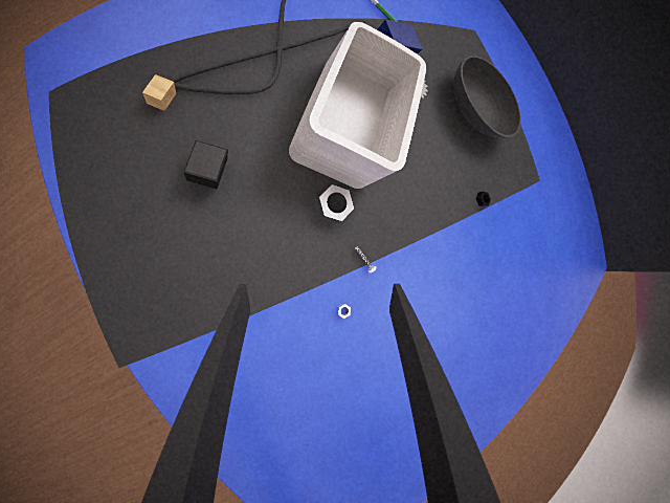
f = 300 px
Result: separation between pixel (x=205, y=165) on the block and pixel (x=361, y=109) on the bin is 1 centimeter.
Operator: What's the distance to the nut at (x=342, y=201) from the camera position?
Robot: About 30.1 centimeters
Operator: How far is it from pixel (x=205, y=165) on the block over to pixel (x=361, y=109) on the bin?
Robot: It looks closer to 18.8 centimeters, so I'd double-check that 1 centimeter.
